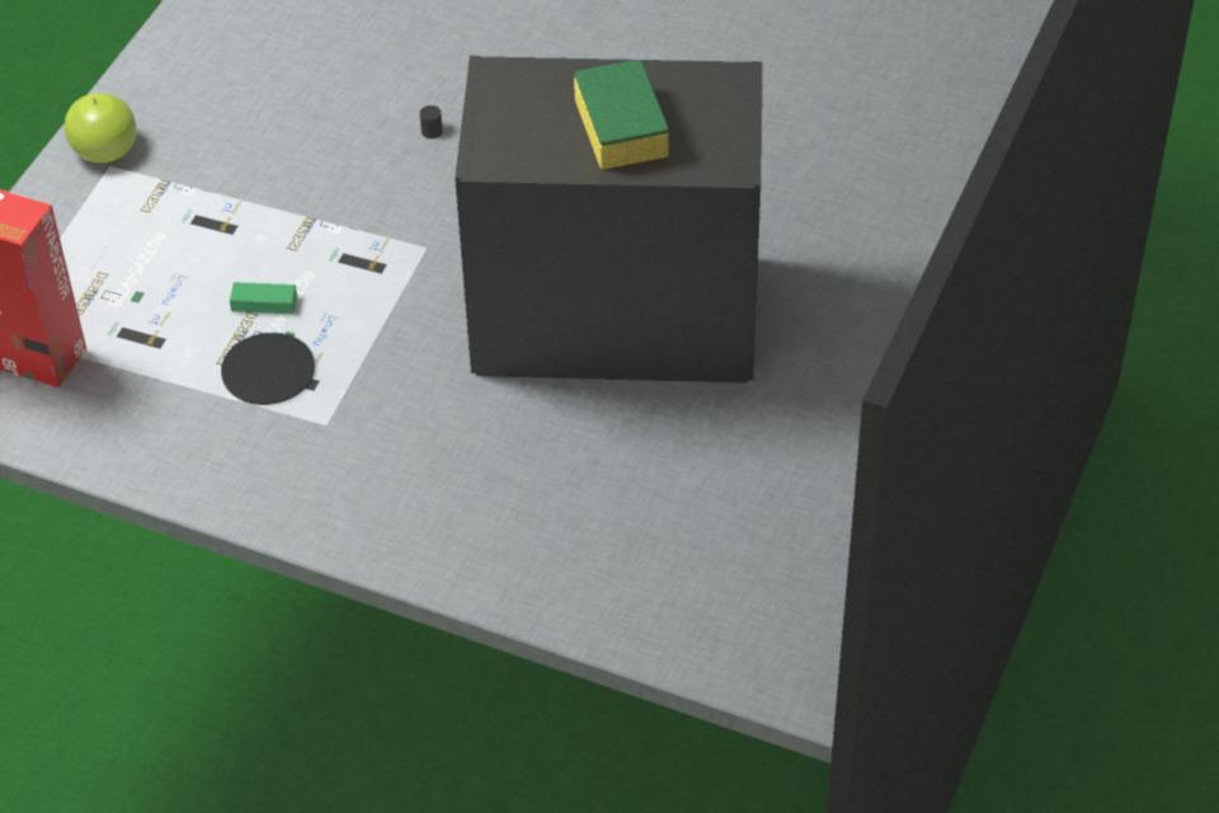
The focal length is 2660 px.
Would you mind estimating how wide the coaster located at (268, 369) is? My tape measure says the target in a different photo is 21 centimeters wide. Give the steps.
Depth ≈ 275.6 cm
Edge pixels: (221, 369), (314, 369)
Size in the image = 314 − 221 = 93 px
Actual size = depth × size in the image / focal length = 275.6 × 93 / 2660 = 9.6 cm
